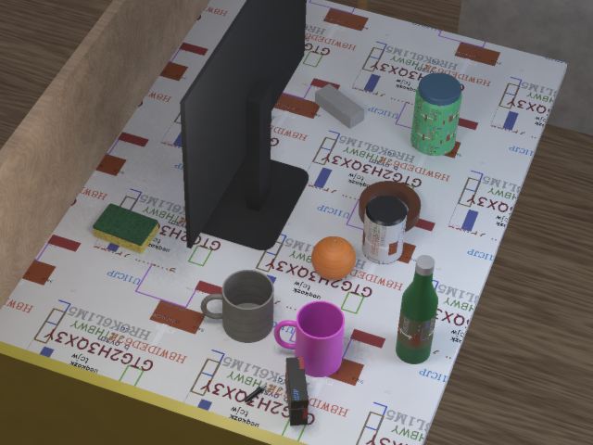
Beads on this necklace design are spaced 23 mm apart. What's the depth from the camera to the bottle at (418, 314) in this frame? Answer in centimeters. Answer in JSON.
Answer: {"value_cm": 231}
